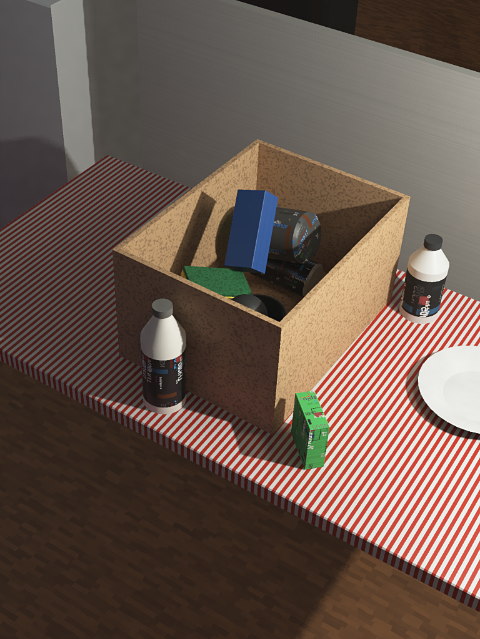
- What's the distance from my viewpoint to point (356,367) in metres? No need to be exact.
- Somewhere near 1.6 m.
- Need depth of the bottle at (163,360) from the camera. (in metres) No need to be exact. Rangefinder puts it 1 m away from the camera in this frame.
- The depth is 1 m.
